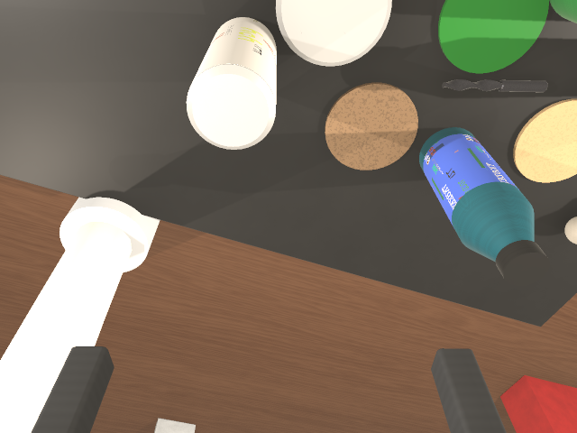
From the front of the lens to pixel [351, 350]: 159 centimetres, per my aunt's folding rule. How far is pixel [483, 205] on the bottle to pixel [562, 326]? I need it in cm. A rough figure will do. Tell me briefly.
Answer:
158 centimetres
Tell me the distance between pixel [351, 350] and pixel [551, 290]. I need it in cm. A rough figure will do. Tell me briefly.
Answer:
It comes to 123 centimetres.
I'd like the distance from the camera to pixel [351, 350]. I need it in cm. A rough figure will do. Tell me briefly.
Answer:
The camera is 159 centimetres from pixel [351, 350].
